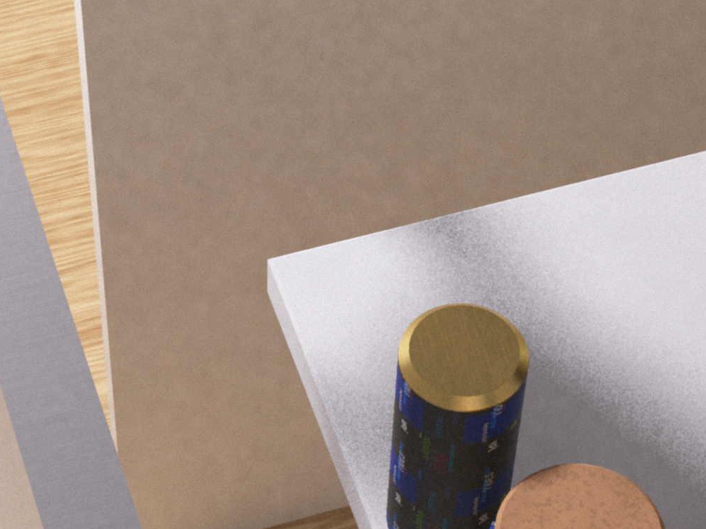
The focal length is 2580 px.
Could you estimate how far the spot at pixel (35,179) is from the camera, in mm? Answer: About 2360 millimetres.
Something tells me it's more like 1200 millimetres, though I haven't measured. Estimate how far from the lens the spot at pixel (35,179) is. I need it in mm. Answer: About 2360 millimetres.
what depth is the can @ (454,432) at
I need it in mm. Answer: About 1043 millimetres.
